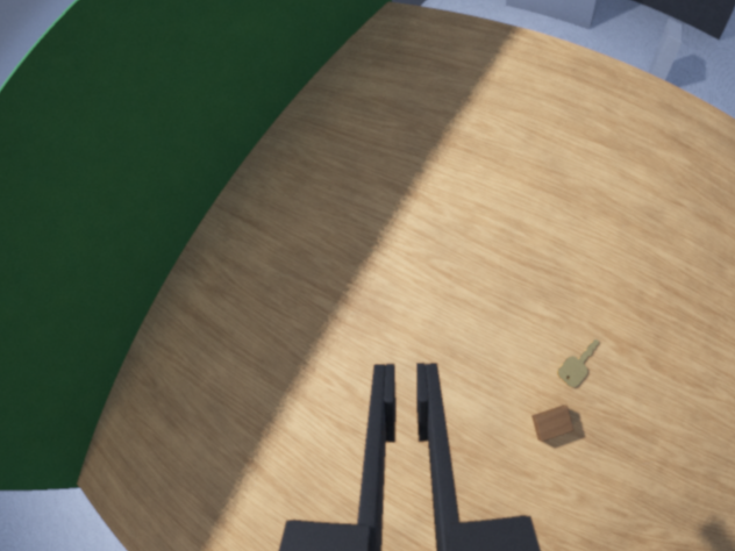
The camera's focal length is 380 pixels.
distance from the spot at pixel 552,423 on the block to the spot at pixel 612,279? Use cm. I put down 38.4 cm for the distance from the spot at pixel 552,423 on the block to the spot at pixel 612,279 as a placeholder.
16.9 cm
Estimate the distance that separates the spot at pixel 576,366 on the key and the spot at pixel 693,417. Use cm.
15.8 cm
